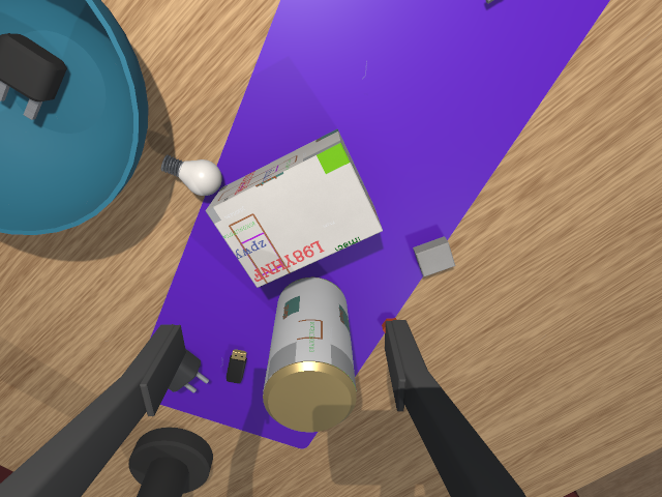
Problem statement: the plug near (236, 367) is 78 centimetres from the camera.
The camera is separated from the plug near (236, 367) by 78 centimetres.
